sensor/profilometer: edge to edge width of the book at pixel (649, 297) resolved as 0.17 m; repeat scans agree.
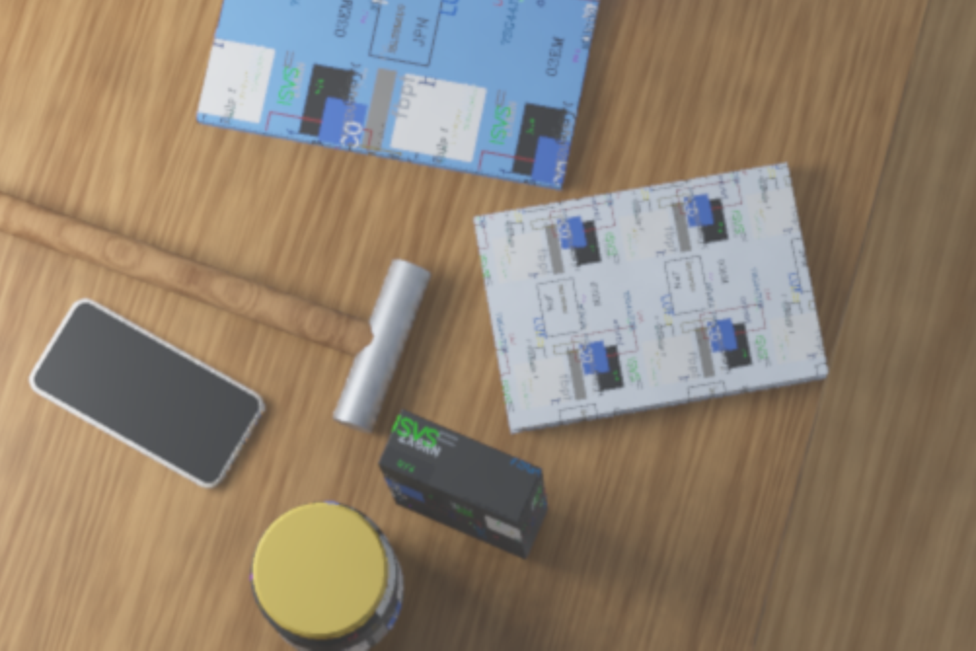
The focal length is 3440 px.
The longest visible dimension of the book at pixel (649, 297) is 0.24 m.
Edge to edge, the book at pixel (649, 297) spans 0.17 m.
